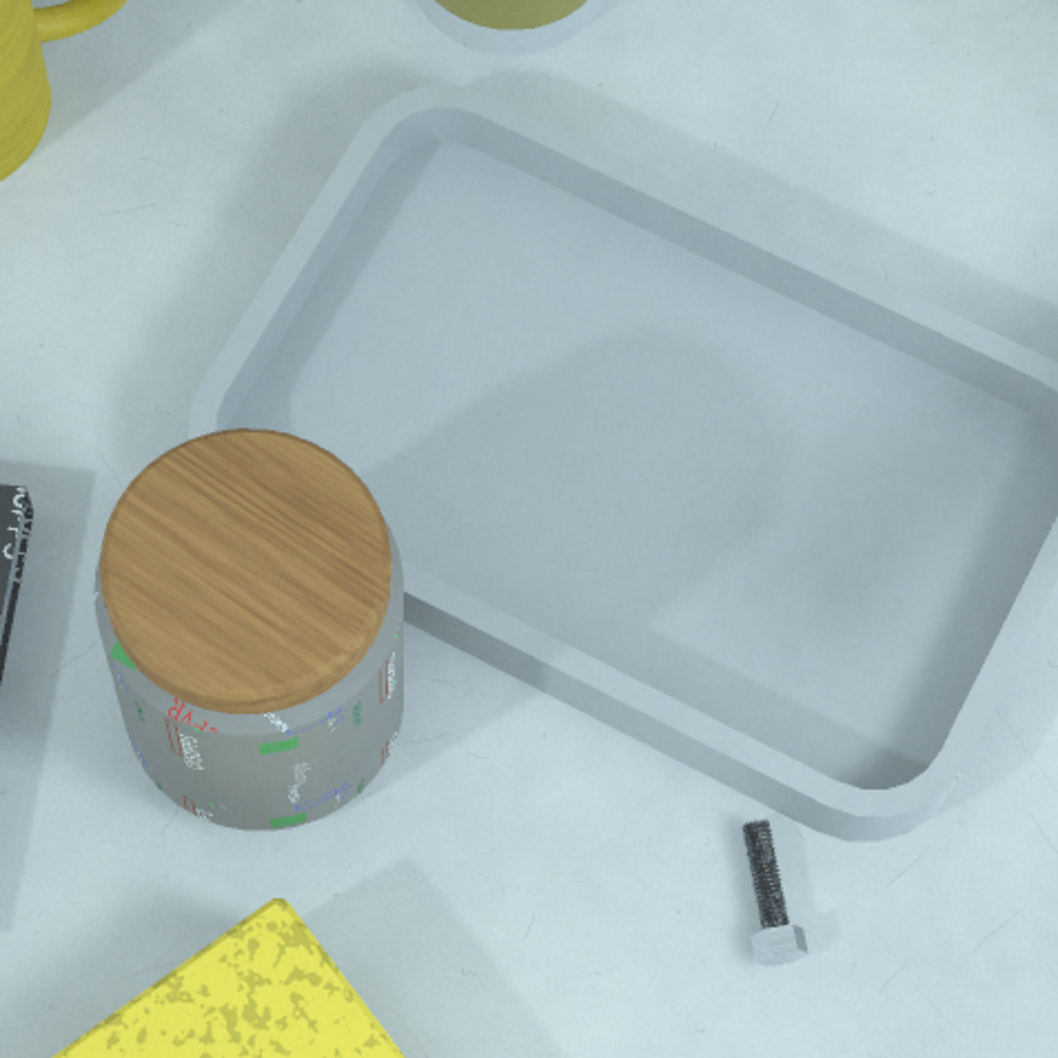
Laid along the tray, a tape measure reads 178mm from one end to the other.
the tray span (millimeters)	178
